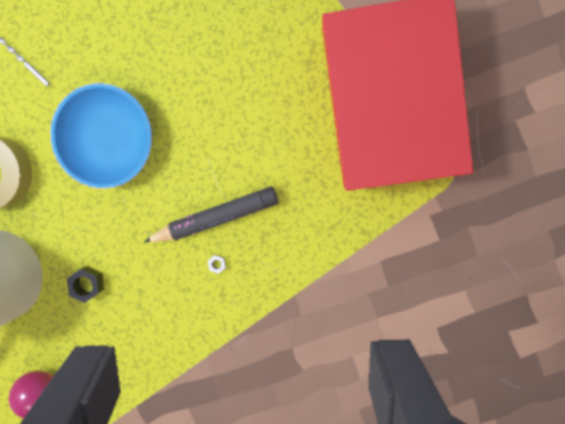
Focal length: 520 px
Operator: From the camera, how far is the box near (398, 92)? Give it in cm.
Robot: 36.1 centimetres.
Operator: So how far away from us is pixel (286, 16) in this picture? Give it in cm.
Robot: 41 centimetres.
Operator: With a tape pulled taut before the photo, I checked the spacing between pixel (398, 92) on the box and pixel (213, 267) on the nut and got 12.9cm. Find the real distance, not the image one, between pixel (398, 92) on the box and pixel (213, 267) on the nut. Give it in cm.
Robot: 12.9 centimetres.
